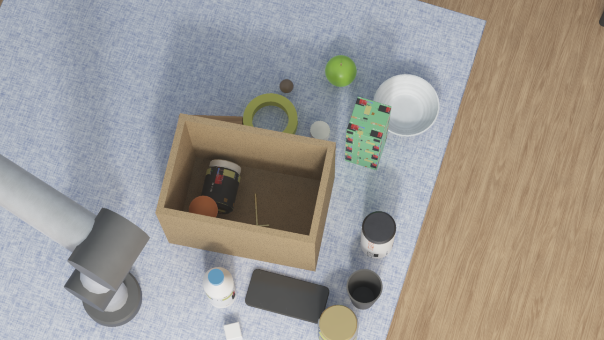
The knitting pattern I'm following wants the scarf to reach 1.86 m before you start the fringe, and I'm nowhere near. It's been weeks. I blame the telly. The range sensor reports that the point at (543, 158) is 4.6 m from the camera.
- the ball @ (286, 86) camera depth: 3.38 m.
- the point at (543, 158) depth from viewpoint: 4.6 m.
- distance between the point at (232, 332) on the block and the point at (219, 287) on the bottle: 0.15 m.
